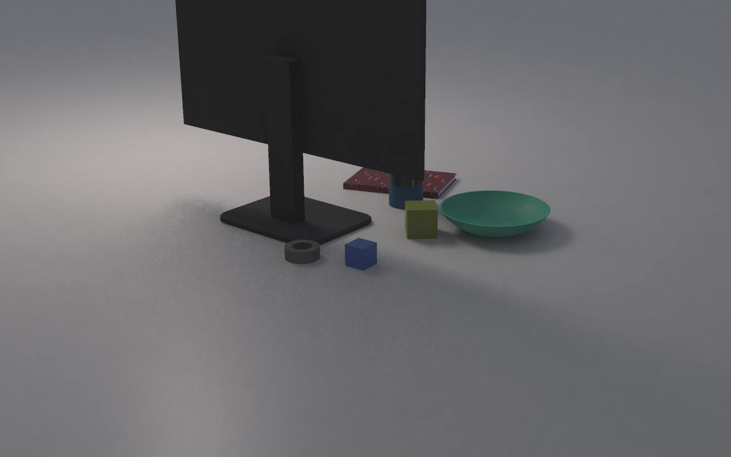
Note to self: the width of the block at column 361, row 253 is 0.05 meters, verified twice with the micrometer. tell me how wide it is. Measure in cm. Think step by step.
Real size = 5.0 cm (your figure)
Answer: 5.0 cm
